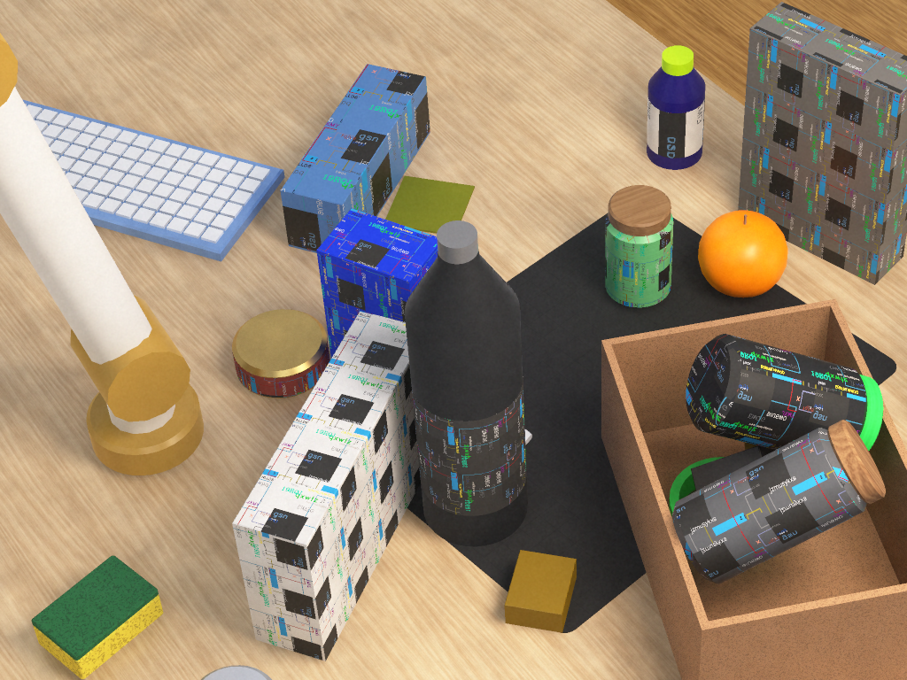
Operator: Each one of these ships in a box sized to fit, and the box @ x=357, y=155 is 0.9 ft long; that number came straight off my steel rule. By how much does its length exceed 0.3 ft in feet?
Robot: 0.6
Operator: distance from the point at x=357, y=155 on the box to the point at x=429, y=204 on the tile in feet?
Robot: 0.4
